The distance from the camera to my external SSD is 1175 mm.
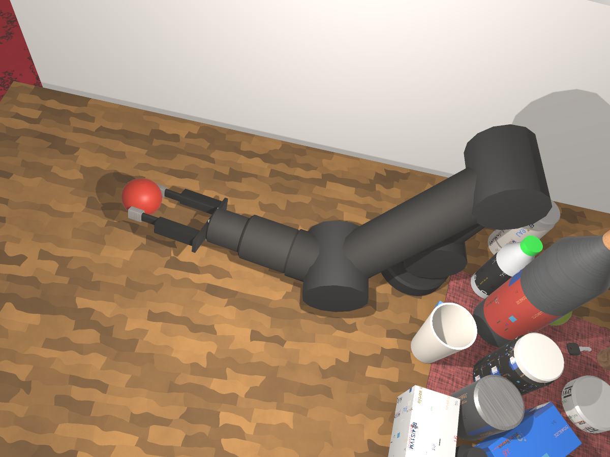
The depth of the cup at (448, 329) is 793 mm.
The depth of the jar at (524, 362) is 683 mm.
